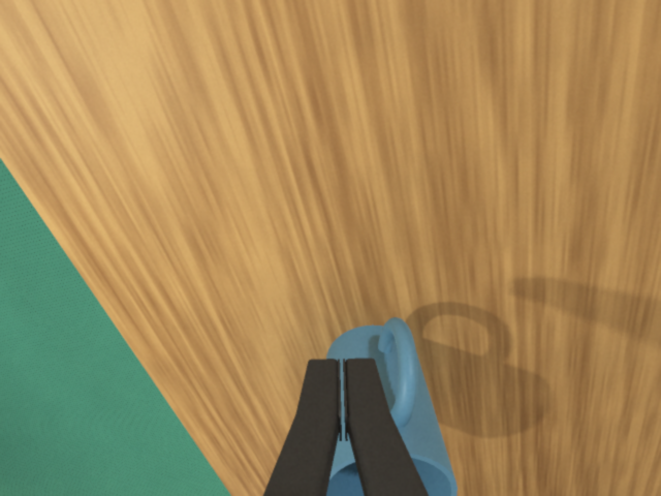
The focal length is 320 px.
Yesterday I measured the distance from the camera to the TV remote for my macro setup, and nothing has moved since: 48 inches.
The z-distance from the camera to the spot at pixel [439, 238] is 8 inches.
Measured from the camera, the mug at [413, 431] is 6 inches away.
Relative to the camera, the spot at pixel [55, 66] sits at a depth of 7 inches.
